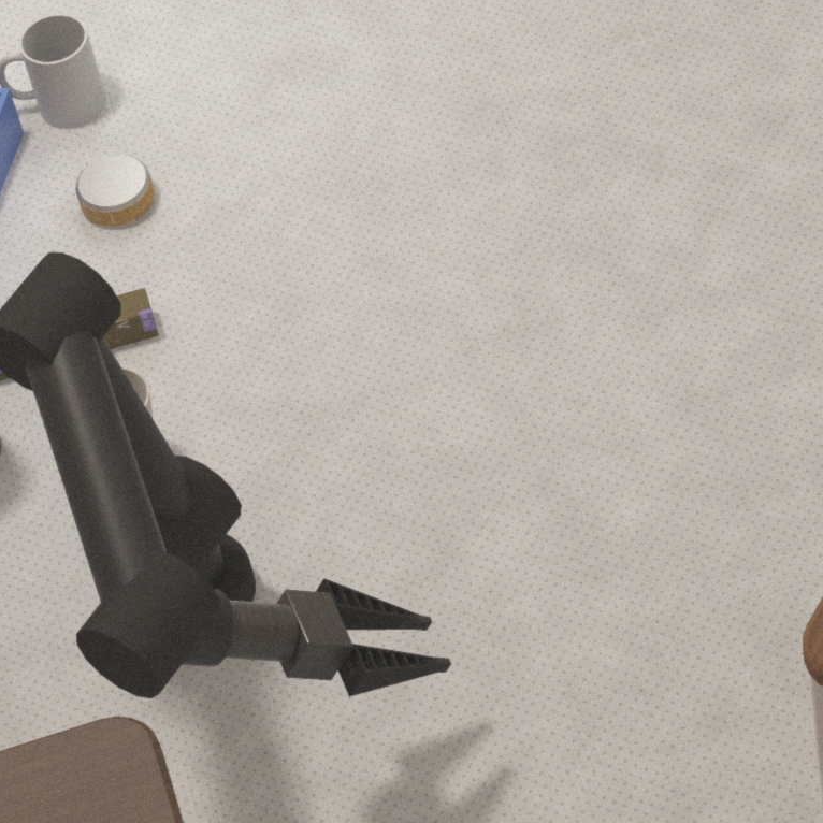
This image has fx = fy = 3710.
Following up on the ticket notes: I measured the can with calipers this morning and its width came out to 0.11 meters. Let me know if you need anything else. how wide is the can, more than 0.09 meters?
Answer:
yep
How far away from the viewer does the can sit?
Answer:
That's 5.36 meters.
